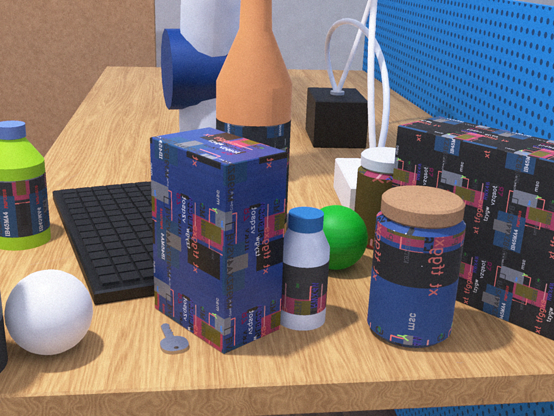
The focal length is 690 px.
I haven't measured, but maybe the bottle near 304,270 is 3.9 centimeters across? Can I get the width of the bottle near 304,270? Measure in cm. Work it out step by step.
Depth ≈ 58.5 cm
Endpoints: (282, 267), (328, 269)
Span in pixels = √((328 - 282)² + (269 - 267)²) = 46 px
Physical span = depth × span in pixels / focal length = 58.5 × 46 / 690 = 3.9 cm
